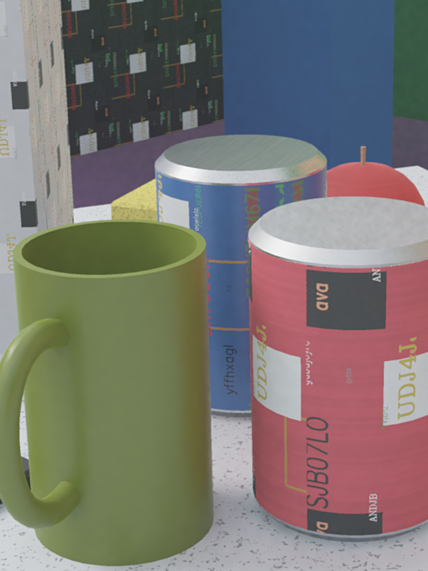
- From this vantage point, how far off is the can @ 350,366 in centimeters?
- Around 45.9 cm
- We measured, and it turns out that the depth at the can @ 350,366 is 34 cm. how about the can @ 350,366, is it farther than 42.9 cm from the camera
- No
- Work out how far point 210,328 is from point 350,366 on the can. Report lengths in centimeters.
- Around 9.2 cm
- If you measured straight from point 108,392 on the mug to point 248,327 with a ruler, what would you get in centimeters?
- Around 9.5 cm
